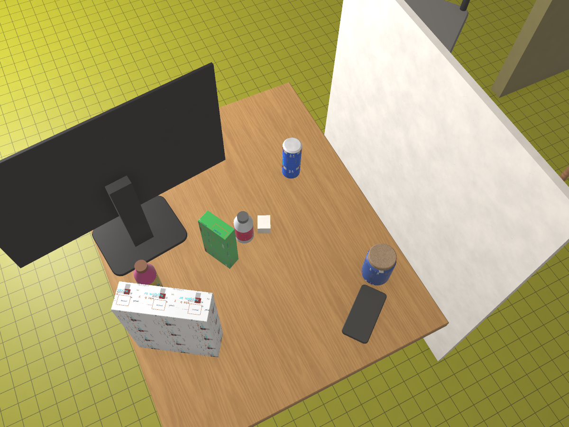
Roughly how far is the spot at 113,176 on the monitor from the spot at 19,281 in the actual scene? Straight-line distance, the spot at 113,176 on the monitor to the spot at 19,281: 1.15 m.
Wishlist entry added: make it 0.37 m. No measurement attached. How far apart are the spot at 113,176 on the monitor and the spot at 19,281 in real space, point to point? The 3D distance between the spot at 113,176 on the monitor and the spot at 19,281 comes to 1.15 m.
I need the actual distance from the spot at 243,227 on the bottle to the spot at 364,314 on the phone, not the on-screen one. Taking depth into account, the spot at 243,227 on the bottle and the spot at 364,314 on the phone are 0.38 m apart.
